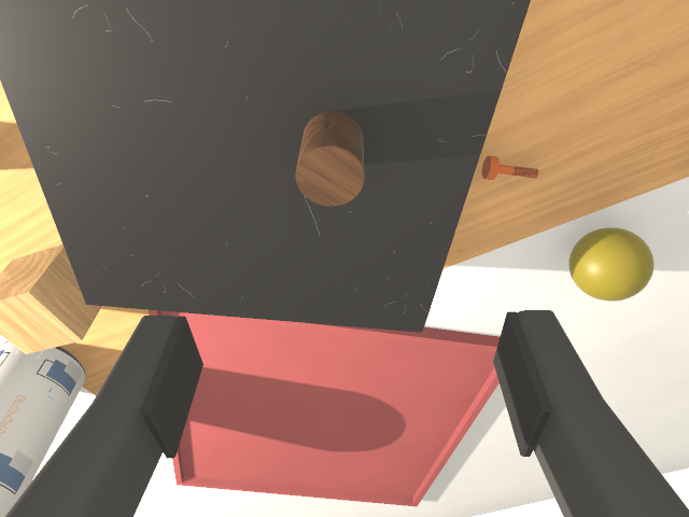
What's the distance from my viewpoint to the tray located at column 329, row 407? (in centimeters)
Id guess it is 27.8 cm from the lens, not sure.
The tray located at column 329, row 407 sits about 38.9cm away.
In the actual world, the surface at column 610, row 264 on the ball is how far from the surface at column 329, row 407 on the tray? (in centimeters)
About 24.7cm apart.
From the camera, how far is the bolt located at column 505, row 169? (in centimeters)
I'd estimate 23.3cm.
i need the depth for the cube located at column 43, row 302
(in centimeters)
It's roughly 25.6cm from the lens.
